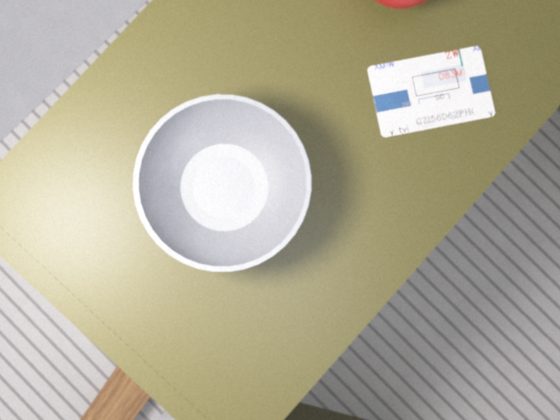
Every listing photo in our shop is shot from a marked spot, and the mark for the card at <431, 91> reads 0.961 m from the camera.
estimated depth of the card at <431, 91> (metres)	0.961
